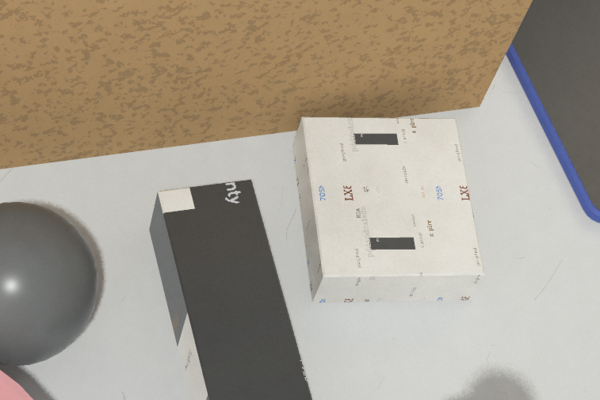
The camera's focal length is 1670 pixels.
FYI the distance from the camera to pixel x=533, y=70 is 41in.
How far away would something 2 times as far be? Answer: That would be 82in.
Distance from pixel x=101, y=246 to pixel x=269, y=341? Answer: 5in
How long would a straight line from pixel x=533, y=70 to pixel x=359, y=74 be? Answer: Straight line: 5in.
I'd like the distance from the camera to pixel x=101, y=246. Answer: It's 37in away.
